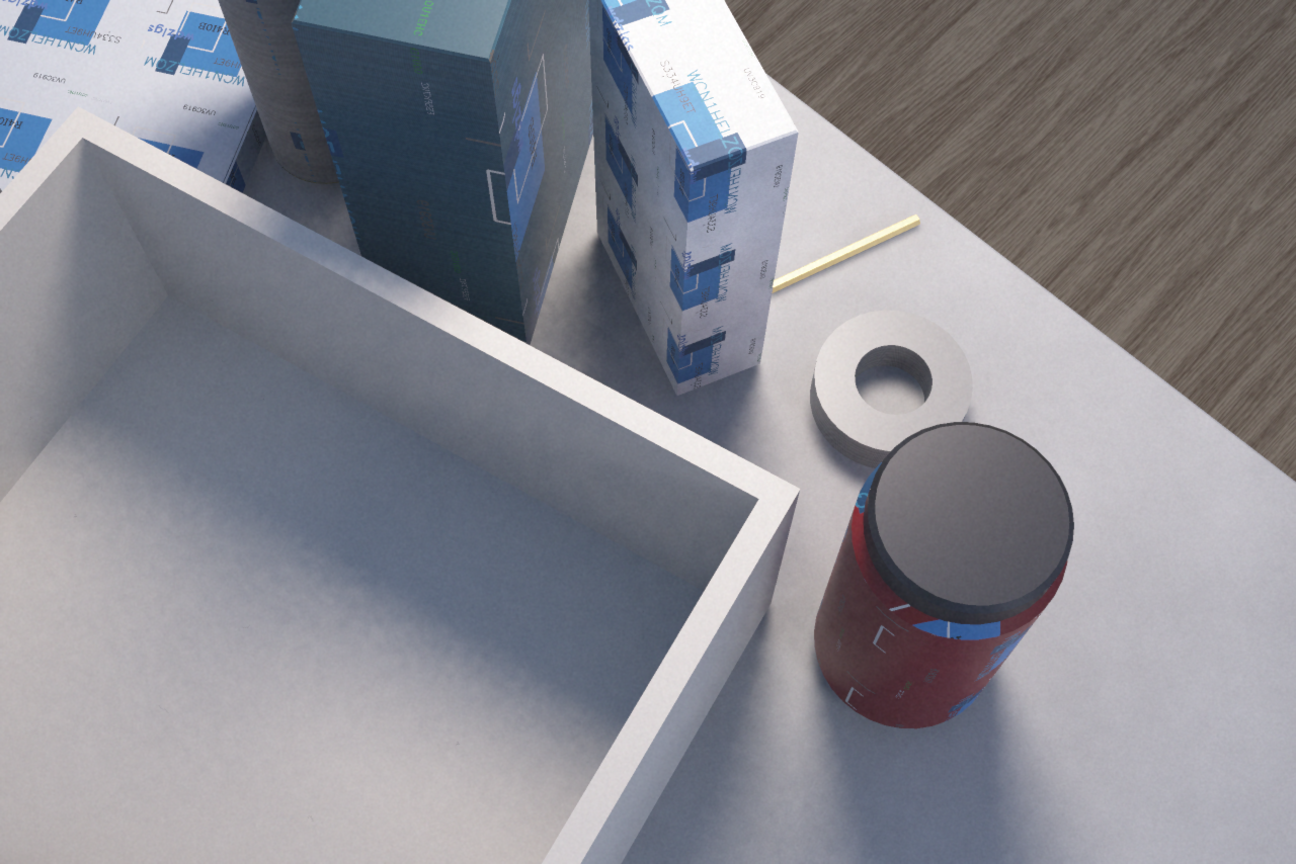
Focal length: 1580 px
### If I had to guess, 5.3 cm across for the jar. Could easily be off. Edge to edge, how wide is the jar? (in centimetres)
My estimate is 6.7 cm.

